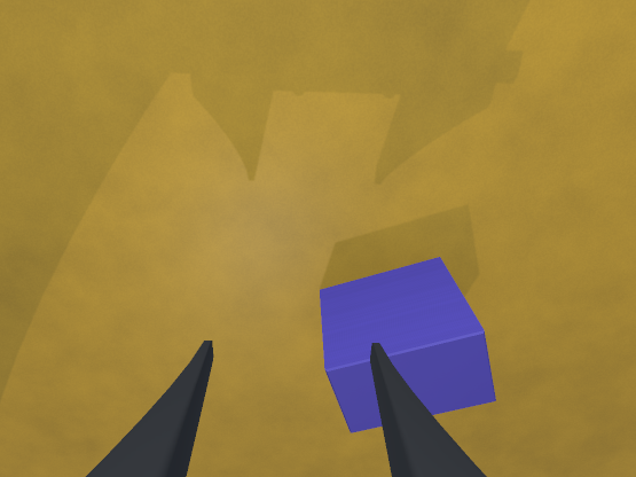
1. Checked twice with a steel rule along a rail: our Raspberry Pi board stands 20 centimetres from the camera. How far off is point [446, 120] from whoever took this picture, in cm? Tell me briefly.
That's 18.1 centimetres.
